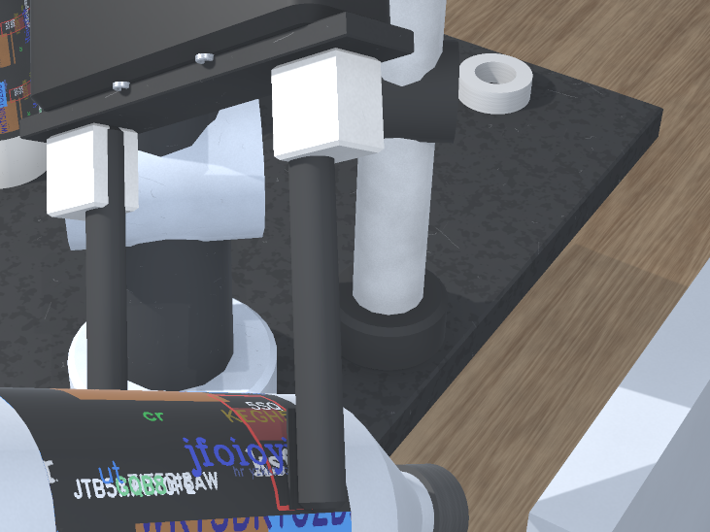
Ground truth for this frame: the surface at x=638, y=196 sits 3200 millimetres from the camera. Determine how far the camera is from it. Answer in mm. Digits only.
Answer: 3200
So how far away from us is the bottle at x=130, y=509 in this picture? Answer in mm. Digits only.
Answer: 417
